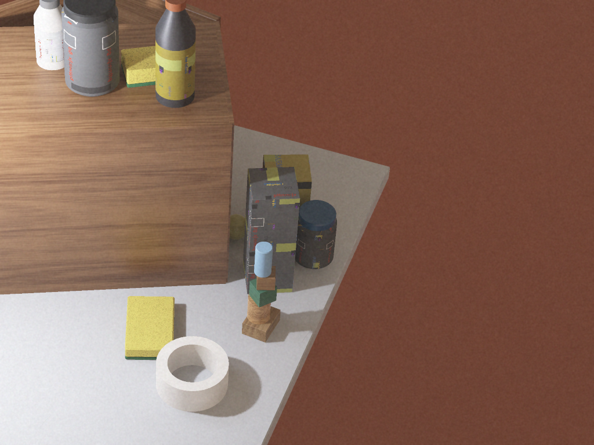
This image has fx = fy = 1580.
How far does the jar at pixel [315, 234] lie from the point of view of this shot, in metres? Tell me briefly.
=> I'd estimate 2.55 meters.
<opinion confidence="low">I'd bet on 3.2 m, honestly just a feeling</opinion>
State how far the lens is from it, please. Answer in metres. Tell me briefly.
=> About 2.55 meters.
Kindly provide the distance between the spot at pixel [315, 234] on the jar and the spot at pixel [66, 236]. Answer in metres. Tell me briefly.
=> About 0.4 meters apart.
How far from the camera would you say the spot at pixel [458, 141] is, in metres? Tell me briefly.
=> 4.06 meters.
